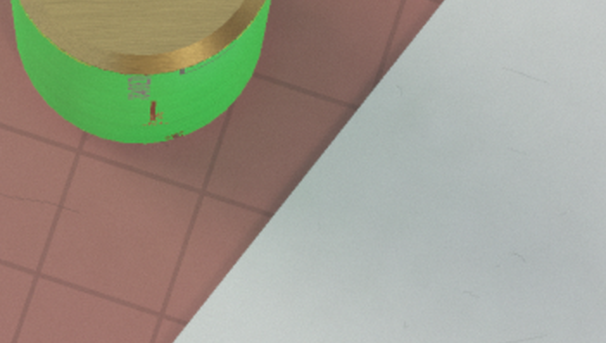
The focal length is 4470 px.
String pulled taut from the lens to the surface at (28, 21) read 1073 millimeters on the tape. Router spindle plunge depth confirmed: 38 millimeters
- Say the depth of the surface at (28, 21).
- 1073 millimeters.
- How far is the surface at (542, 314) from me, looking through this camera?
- 1177 millimeters.
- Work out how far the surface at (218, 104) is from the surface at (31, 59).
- 54 millimeters.
